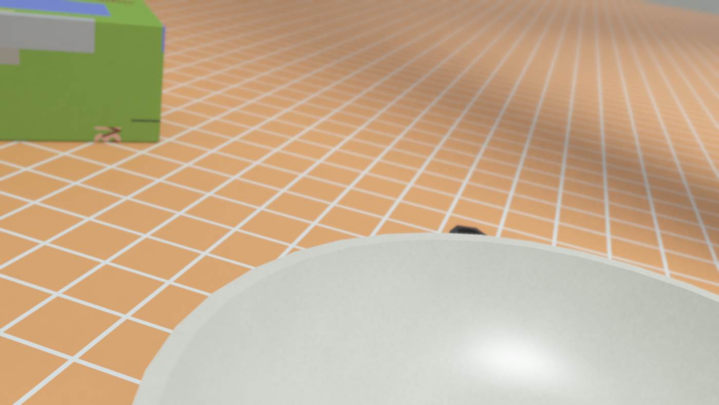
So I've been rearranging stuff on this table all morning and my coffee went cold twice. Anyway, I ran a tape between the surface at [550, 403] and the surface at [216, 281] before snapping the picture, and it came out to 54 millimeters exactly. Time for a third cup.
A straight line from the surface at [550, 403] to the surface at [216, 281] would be 54 millimeters long.
